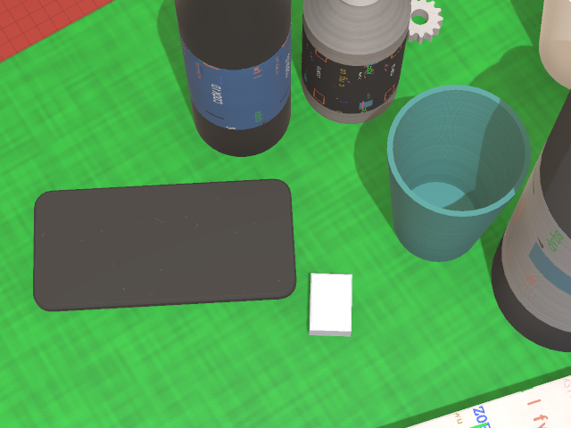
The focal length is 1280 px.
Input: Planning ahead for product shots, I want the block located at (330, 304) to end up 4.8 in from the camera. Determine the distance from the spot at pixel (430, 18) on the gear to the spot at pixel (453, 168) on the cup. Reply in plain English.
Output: Straight-line distance, the spot at pixel (430, 18) on the gear to the spot at pixel (453, 168) on the cup: 4.3 in.
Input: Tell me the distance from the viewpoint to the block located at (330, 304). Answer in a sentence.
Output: Seen from the camera, the block located at (330, 304) lies at a depth of 28.7 in.
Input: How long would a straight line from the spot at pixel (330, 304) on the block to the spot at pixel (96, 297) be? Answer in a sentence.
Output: The Euclidean distance from the spot at pixel (330, 304) on the block to the spot at pixel (96, 297) measures 5.3 in.
